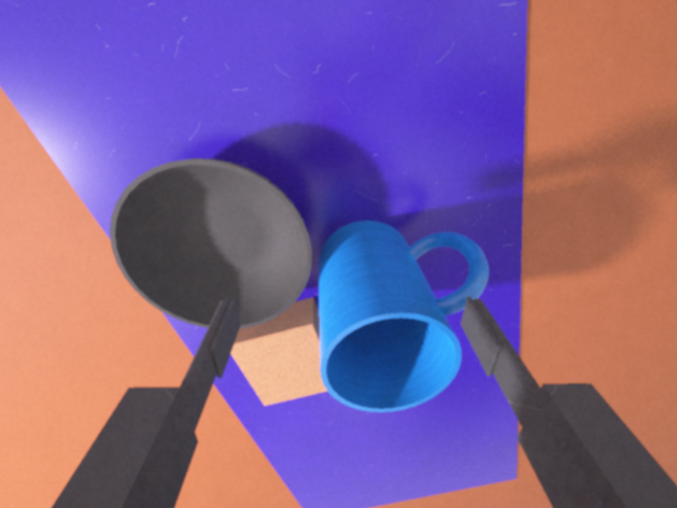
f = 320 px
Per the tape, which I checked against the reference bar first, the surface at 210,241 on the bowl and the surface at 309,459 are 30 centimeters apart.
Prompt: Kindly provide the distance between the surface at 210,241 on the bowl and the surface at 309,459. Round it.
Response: 30 centimeters.

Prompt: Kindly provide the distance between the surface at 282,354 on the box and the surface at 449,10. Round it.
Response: 24 centimeters.

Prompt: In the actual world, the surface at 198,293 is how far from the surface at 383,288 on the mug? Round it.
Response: 14 centimeters.

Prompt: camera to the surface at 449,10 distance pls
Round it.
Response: 17 centimeters.

